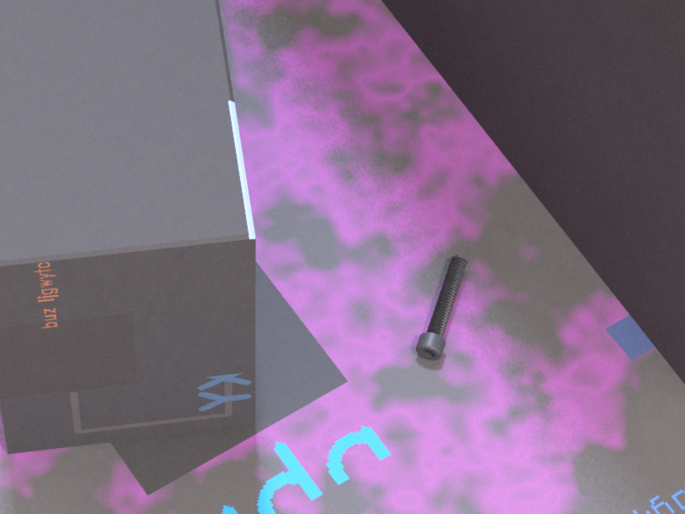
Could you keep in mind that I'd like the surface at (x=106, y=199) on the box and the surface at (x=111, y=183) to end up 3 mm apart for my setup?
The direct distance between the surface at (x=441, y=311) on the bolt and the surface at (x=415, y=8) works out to 82 mm.
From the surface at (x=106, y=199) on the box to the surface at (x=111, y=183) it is 4 mm.
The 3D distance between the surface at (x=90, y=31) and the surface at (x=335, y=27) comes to 115 mm.
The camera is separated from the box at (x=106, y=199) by 551 mm.
